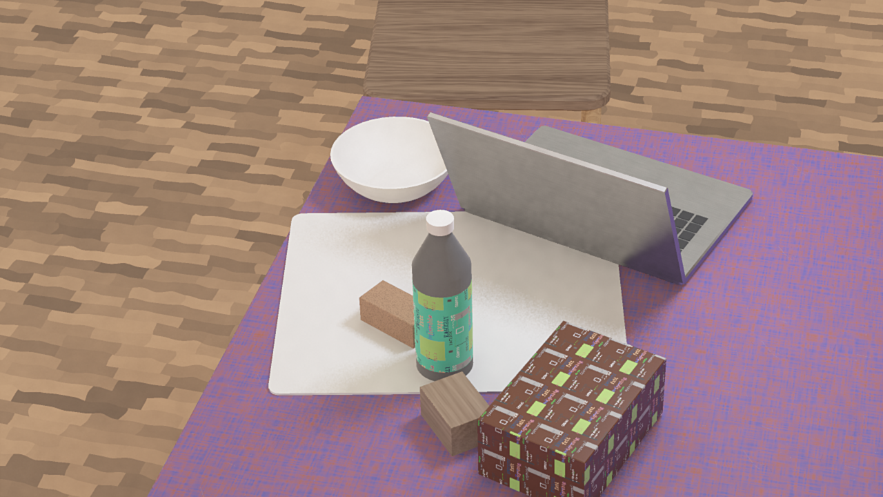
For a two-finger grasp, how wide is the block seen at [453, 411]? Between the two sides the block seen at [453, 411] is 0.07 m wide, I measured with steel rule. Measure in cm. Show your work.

True size ≈ 7.0 cm (as stated)
There's nothing to calculate: the width is 7.0 cm.
